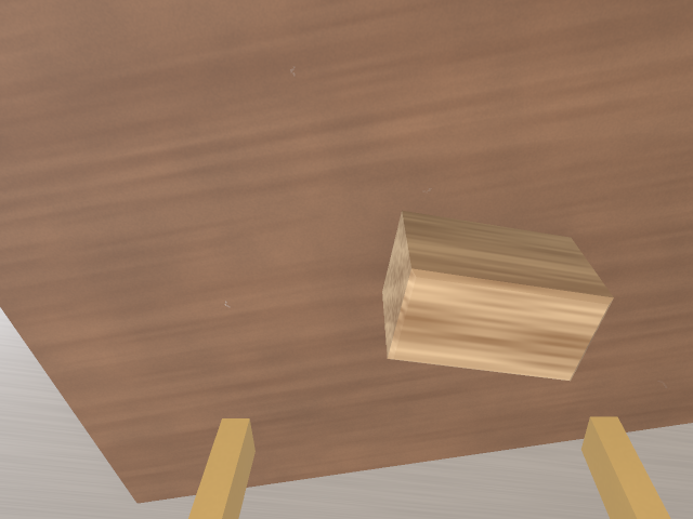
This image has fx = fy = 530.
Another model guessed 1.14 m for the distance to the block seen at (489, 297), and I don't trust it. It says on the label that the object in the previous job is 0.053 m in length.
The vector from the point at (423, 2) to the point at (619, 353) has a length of 0.149 m.
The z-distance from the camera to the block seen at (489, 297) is 0.141 m.
